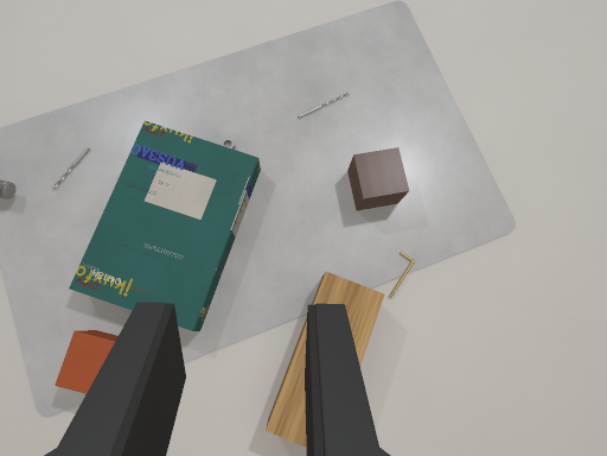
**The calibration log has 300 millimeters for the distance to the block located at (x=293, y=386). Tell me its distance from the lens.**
300 millimeters.

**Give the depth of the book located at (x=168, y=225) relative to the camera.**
331 millimeters.

